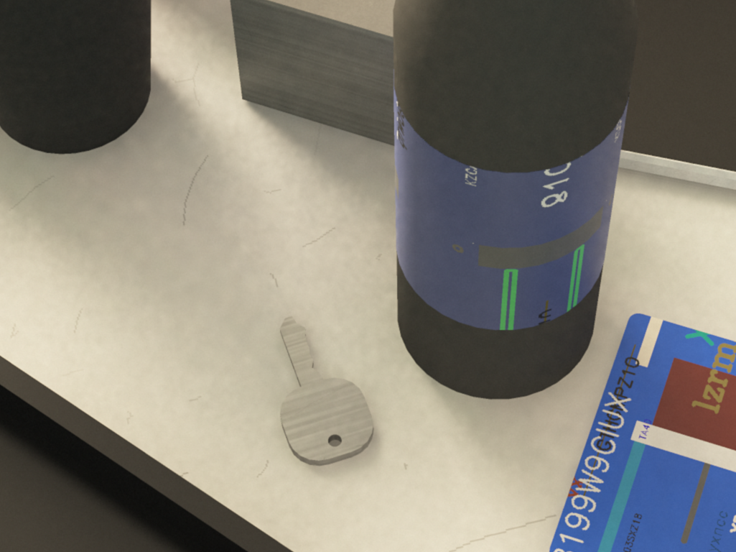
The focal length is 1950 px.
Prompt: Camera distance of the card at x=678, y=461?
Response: 0.562 m

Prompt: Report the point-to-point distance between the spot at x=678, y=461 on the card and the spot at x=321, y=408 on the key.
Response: 0.105 m

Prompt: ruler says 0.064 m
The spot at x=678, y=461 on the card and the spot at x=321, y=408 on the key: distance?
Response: 0.064 m

